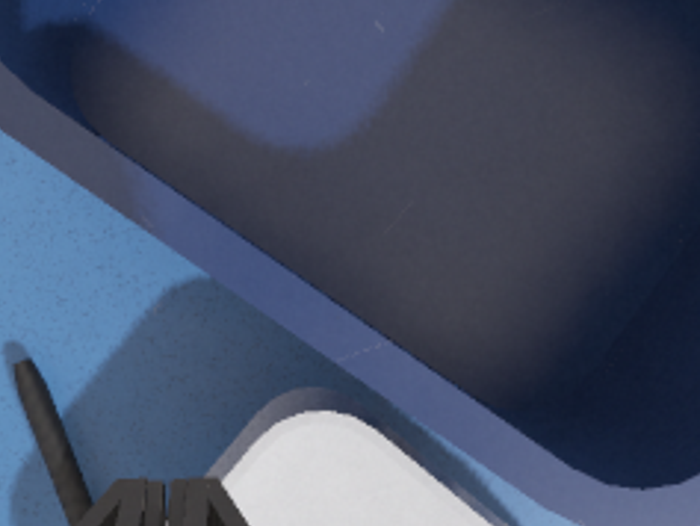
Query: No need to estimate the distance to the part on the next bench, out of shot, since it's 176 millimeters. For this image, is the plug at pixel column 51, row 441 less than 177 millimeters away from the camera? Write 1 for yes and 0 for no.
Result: 0
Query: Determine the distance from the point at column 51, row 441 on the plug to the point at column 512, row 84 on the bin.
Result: 128 millimeters
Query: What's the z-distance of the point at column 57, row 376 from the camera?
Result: 233 millimeters
